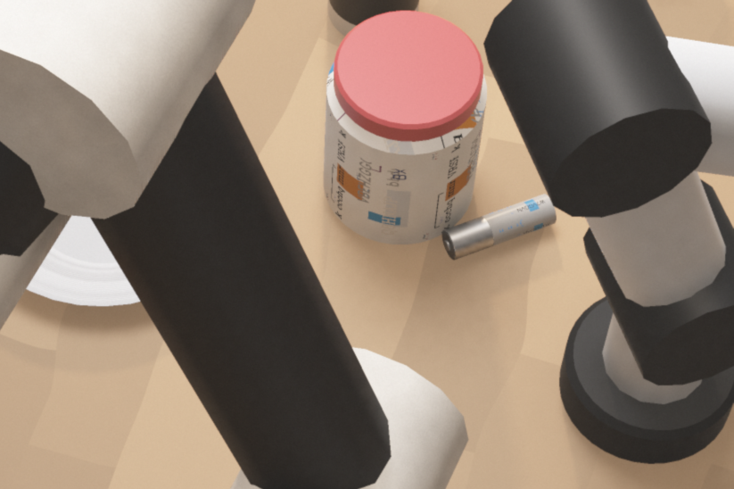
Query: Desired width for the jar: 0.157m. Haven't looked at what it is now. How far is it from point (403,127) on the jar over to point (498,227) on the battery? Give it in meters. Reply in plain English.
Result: Point (403,127) on the jar and point (498,227) on the battery are 0.113m apart.
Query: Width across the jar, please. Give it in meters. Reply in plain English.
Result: In reality, the jar is 0.086m wide.
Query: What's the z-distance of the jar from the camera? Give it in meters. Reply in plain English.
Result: The jar sits 1.093m from the camera.
